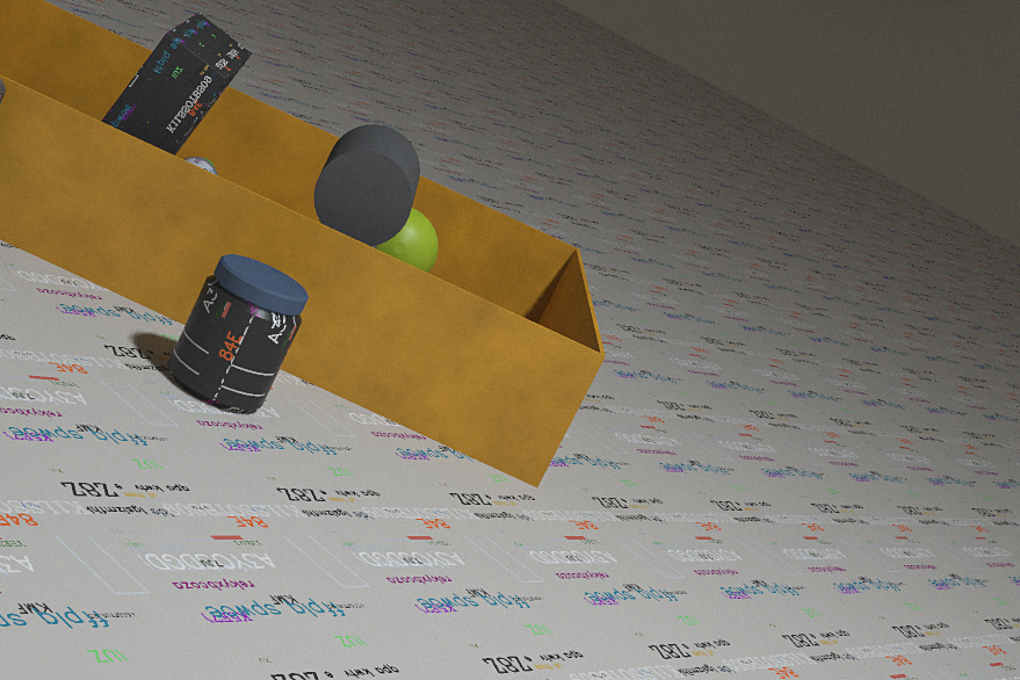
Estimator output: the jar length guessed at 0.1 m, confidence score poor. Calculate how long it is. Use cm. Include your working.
Depth: about 145.1 cm
Edge pixels: (206, 402), (270, 265)
Size in pixels = sqrt((270 - 206)^2 + (402 - 265)^2) = 151 px
Focal length: about 2020 px
True size = depth * size in pixels / focal length = 145.1 * 151 / 2020 = 10.8 cm
